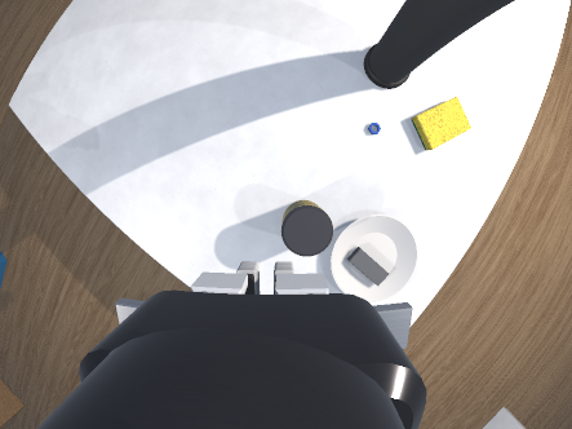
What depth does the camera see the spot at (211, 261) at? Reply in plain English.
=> The spot at (211, 261) has a depth from the camera of 54 centimeters.
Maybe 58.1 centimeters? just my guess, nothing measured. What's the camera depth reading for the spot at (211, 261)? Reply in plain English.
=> The camera sees the spot at (211, 261) at a depth of 54 centimeters.
